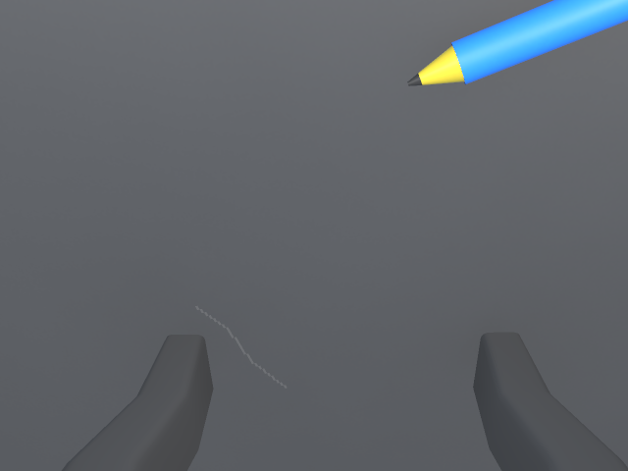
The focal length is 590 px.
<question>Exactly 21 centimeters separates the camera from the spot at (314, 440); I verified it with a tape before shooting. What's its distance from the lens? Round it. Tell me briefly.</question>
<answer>The camera depth at the spot at (314, 440) is 21 centimeters.</answer>
